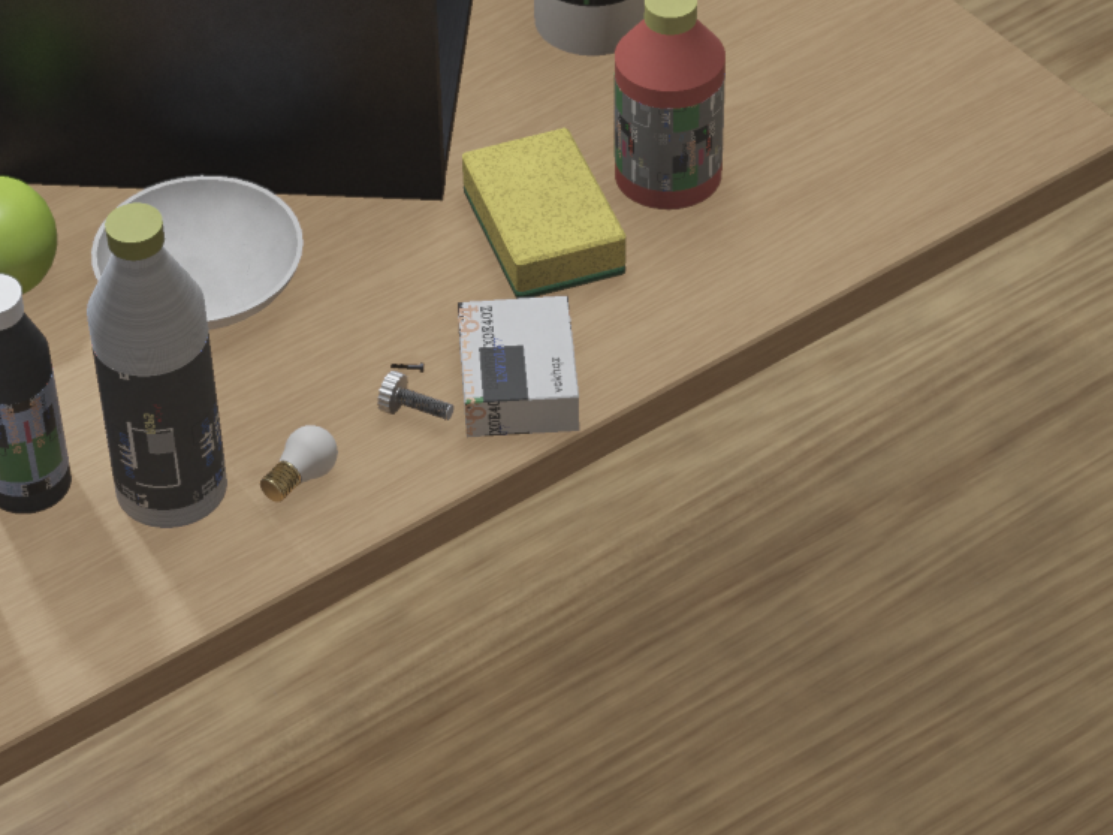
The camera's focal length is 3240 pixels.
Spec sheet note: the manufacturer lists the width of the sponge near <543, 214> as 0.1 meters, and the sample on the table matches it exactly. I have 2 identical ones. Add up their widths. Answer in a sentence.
It works out to 0.2 meters.

